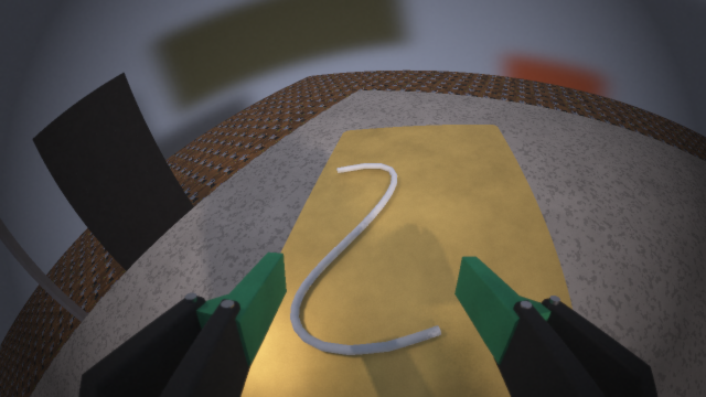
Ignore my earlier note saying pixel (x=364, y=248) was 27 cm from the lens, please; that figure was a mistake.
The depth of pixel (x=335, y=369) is 13 cm.
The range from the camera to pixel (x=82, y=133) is 95 cm.
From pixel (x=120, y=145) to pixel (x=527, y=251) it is 206 cm.
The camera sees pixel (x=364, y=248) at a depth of 20 cm.
